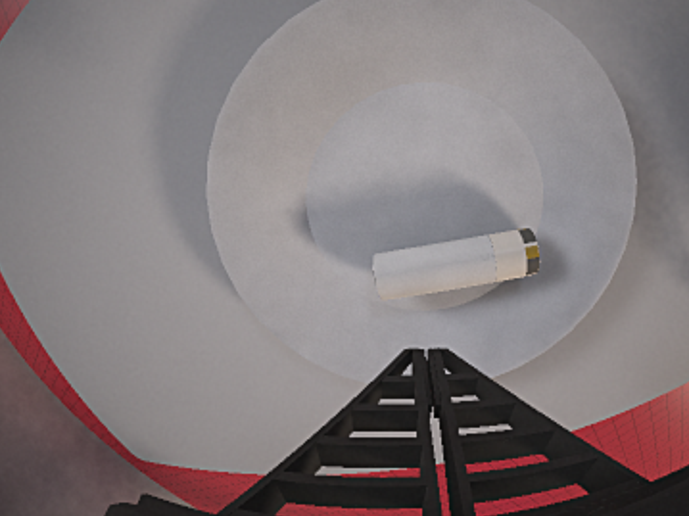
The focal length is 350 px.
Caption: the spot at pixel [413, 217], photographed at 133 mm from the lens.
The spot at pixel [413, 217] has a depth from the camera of 133 mm.
